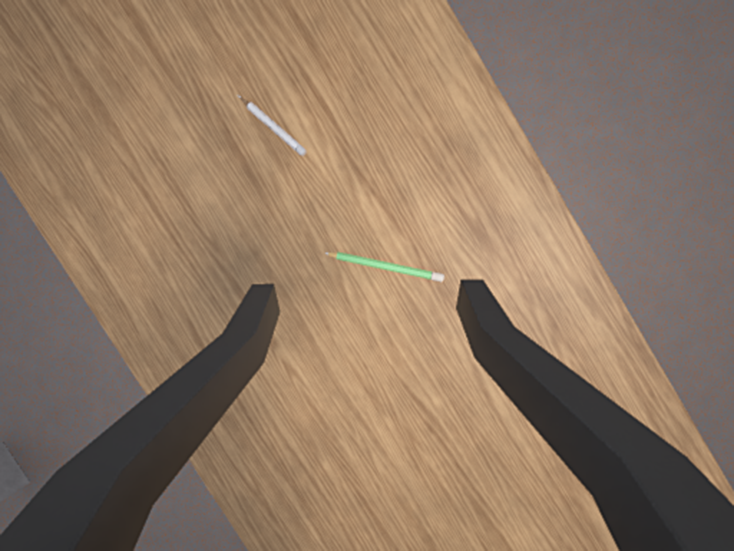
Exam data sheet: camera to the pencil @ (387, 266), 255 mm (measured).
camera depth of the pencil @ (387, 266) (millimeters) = 255
